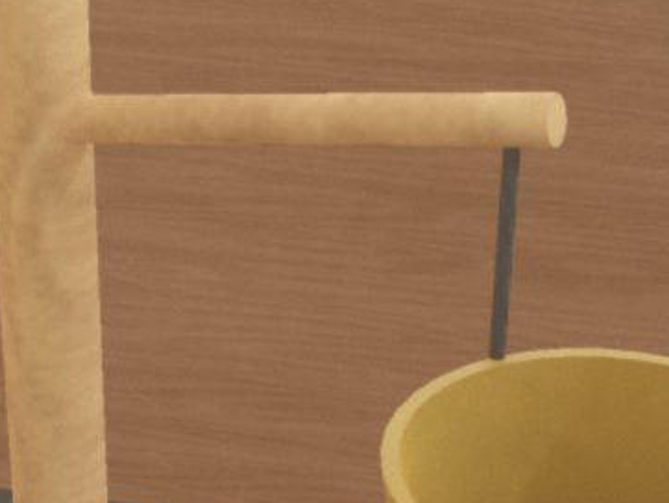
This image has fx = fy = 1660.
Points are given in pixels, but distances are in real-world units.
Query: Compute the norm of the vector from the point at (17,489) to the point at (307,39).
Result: About 16.9 inches.
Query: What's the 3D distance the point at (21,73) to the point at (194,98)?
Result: About 1.4 inches.
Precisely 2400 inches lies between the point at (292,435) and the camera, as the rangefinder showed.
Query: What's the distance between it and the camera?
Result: Roughly 34 inches. The 2400 inches figure must have the wrong number or unit.
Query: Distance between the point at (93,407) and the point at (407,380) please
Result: About 18.8 inches.
